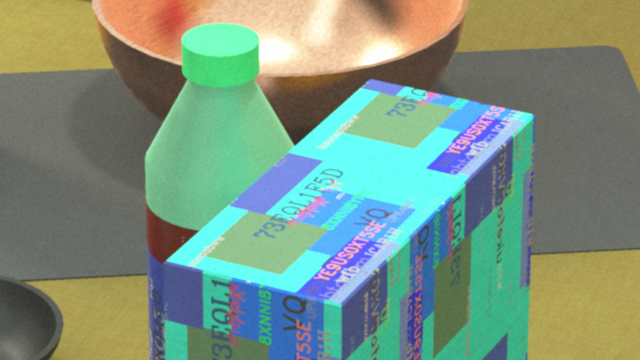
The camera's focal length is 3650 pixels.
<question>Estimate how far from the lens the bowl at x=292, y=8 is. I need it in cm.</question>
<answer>around 176.5 cm</answer>
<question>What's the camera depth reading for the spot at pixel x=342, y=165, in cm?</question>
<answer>around 126 cm</answer>
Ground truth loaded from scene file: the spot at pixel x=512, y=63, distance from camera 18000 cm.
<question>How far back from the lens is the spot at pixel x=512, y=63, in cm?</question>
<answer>18000 cm can't be right. It looks like about 177.8 cm.</answer>
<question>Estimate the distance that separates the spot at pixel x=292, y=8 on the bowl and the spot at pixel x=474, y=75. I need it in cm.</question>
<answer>around 9.4 cm</answer>
